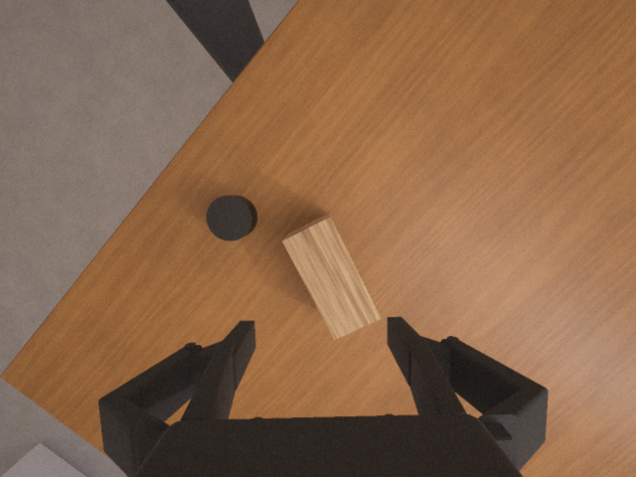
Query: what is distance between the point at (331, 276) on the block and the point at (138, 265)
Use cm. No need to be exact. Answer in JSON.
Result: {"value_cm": 20}
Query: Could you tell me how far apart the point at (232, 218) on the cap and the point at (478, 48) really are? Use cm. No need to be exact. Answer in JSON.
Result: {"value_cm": 26}
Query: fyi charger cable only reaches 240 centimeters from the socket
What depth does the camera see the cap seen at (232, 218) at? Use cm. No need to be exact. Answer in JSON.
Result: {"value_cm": 26}
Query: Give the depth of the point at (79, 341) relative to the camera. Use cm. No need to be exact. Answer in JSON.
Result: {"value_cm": 30}
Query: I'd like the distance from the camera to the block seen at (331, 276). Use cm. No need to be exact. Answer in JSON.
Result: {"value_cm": 24}
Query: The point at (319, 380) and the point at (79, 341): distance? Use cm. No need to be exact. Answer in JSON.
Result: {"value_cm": 25}
